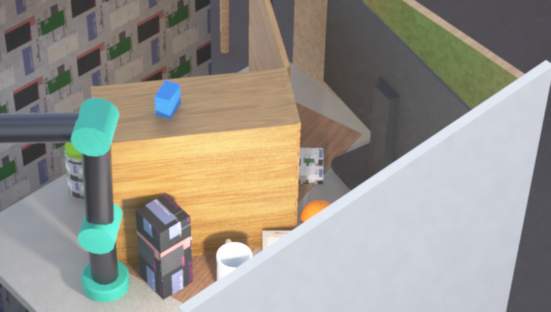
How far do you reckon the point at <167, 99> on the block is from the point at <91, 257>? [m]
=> 0.37
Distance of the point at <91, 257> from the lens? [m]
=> 3.08
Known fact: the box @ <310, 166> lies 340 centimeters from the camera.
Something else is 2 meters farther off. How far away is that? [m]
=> 5.4
